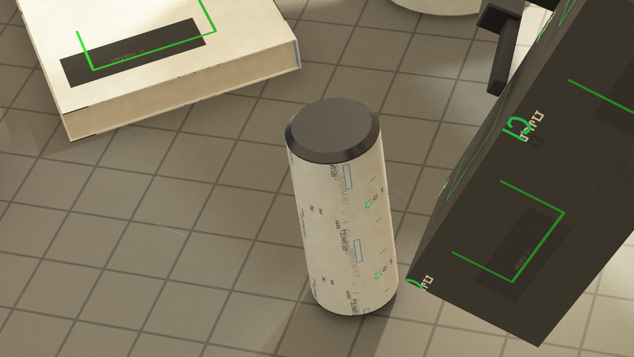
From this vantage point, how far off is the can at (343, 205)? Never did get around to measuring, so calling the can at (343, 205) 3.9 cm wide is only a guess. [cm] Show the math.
Physical size ≈ 5.2 cm
Endpoints: (298, 214), (388, 199)
Size in pixels = √((388 - 298)² + (214 - 199)²) = 91 px
Focal length ≈ 1690 px
Distance = focal length · physical size / size in pixels = 1690 · 5.2 / 91 = 96.6 cm
